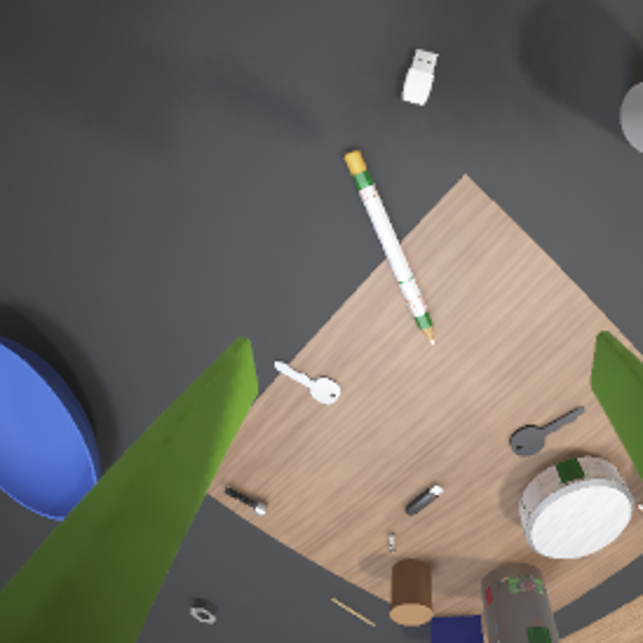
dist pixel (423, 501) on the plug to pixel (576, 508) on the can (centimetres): 11.1
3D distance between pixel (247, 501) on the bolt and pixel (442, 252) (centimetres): 24.1
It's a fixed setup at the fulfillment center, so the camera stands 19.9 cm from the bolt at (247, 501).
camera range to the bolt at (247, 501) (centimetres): 19.9
